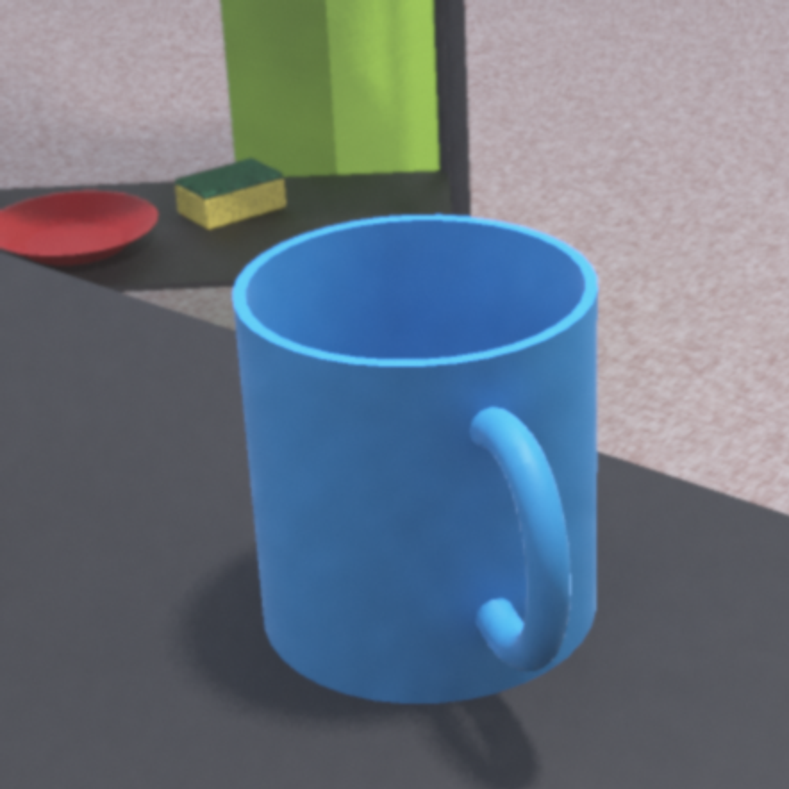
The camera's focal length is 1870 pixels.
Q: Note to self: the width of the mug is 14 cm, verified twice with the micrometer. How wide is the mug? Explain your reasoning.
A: Physical span = 14.0 cm (your figure)
So the width is 14.0 cm.
